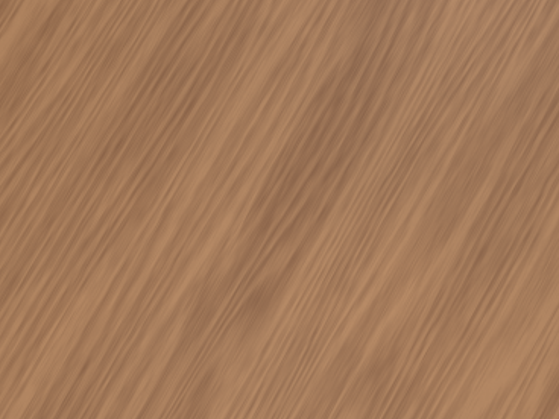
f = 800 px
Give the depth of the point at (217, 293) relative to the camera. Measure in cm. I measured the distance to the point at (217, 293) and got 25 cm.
25 cm from the camera.
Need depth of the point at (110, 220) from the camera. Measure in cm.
The camera is 25.5 cm from the point at (110, 220).
